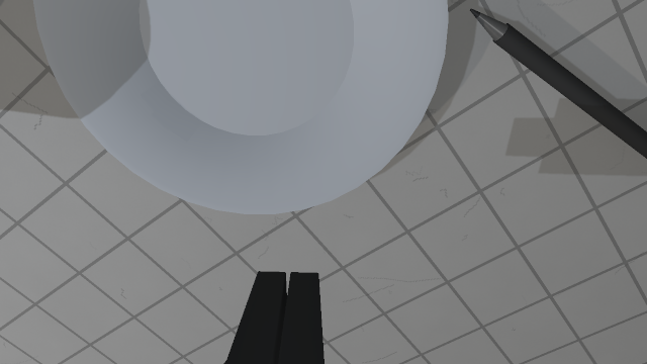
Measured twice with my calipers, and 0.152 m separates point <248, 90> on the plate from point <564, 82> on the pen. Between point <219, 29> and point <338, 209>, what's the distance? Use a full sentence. Point <219, 29> and point <338, 209> are 0.116 m apart.
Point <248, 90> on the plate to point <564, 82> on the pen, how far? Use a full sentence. The segment joining point <248, 90> on the plate and point <564, 82> on the pen has a length of 0.152 m.
